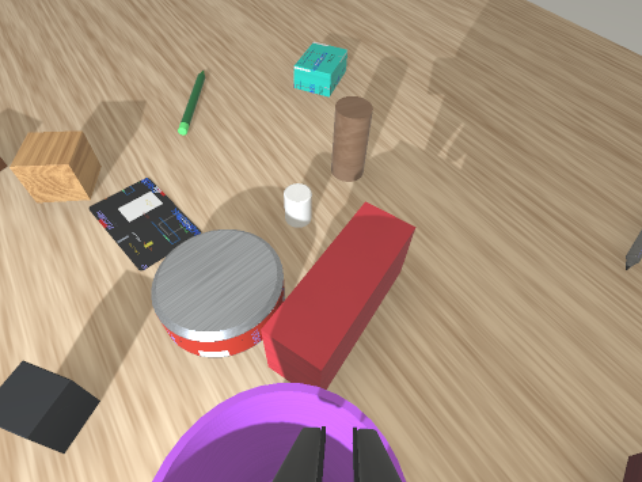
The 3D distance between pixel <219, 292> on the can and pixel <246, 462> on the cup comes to 103 millimetres.
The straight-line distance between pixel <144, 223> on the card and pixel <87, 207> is 54 millimetres.
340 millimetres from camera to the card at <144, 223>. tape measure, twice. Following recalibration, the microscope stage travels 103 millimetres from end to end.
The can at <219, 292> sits 266 millimetres from the camera.
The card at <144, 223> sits 340 millimetres from the camera.
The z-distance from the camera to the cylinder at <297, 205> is 318 millimetres.
